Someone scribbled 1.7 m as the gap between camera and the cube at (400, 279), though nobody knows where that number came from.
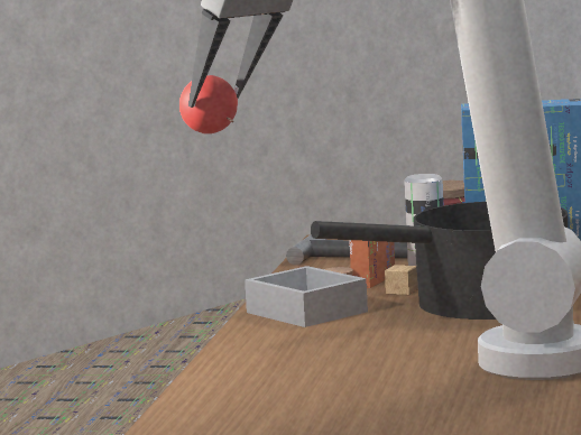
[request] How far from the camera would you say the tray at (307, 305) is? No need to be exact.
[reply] 2.7 m.
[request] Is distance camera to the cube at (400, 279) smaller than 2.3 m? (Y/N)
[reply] N.
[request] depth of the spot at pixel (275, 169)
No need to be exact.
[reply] 6.3 m.
